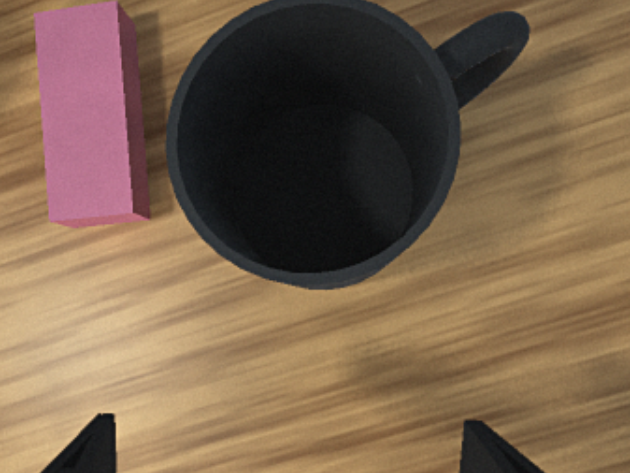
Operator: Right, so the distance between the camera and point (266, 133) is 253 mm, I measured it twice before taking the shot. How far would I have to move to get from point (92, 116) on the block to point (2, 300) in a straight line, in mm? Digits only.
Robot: 81
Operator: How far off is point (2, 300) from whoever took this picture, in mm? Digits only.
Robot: 256
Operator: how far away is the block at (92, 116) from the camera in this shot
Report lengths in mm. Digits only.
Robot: 238
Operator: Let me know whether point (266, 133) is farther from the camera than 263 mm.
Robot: No.
